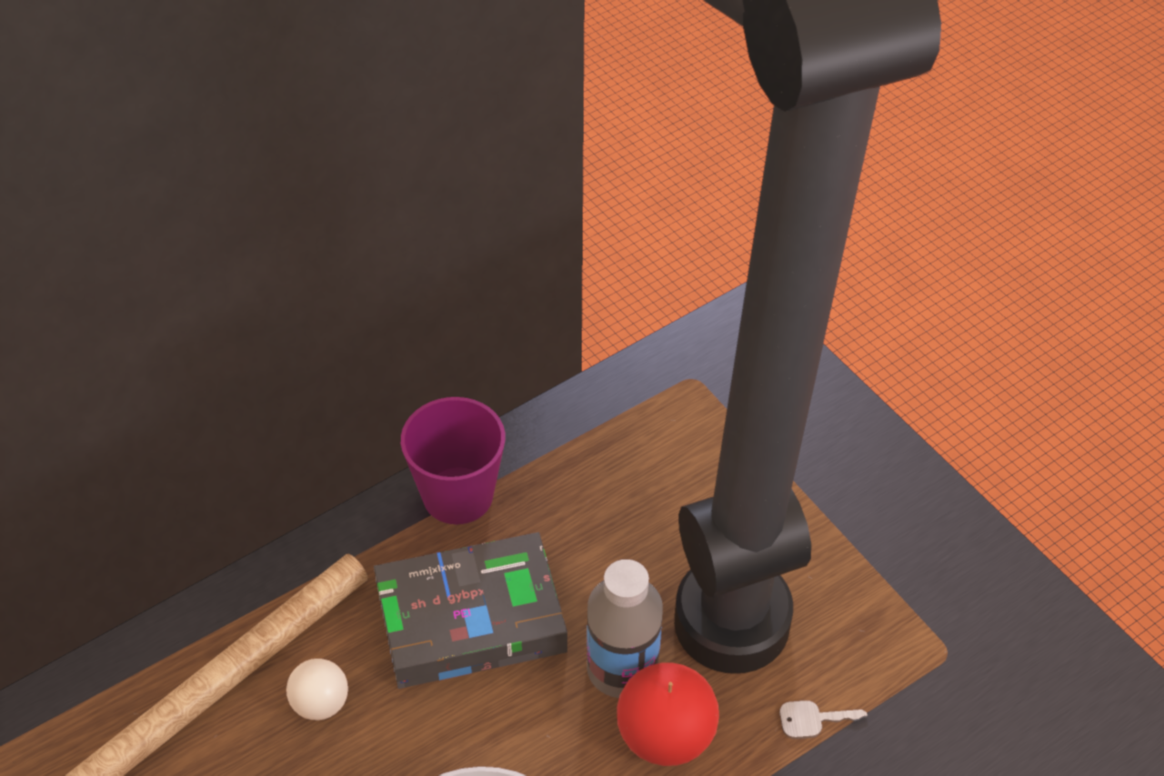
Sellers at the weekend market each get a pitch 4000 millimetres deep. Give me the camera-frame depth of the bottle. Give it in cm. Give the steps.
Actual size ≈ 5.0 cm
Edges: (588, 627), (660, 629)
Size in pixels = √((660 - 588)² + (629 - 627)²) = 72 px
Focal length ≈ 1710 px
Depth = focal length × actual size / size in pixels = 1710 × 5.0 / 72 = 118.8 cm
